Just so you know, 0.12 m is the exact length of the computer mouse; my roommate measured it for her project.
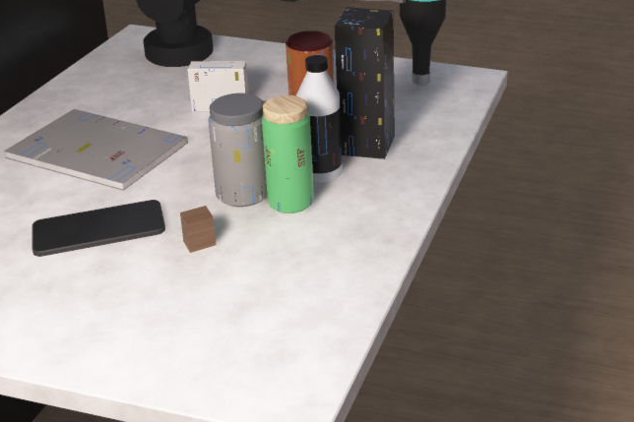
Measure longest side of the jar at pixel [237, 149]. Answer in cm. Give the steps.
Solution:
Distance from the camera ≈ 135.8 cm
Endpoints: (234, 93), (239, 205)
Apparent span = √((239 - 234)² + (205 - 93)²) = 112 px
Focal length ≈ 1020 px
Physical span = distance from the camera × apparent span / focal length = 135.8 × 112 / 1020 = 14.9 cm
